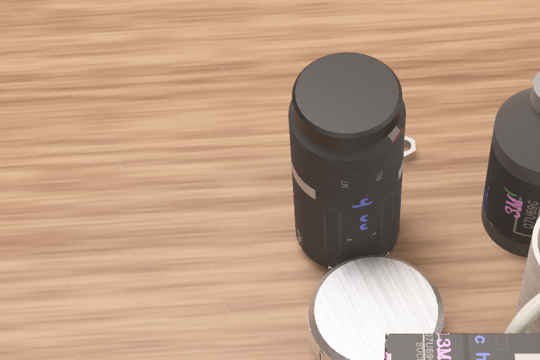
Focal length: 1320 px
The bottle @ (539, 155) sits 798 millimetres from the camera.
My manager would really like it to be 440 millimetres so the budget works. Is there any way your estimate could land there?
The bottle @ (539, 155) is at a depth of 798 millimetres.
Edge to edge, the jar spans 67 millimetres.
